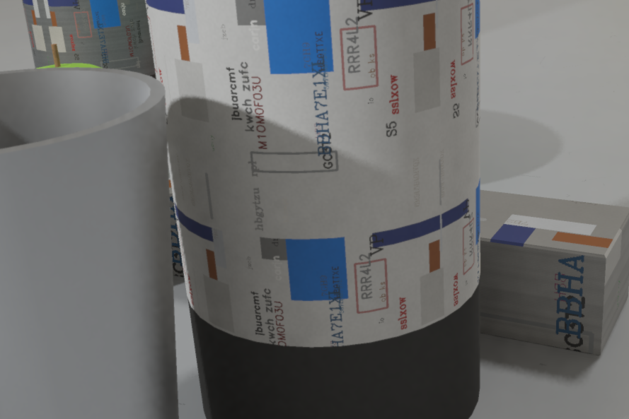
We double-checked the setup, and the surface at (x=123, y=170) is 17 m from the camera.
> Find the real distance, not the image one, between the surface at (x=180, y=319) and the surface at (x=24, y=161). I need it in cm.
19 cm
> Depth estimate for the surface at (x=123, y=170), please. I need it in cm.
About 17.1 cm, going by the photo. Is 17 m a typo?
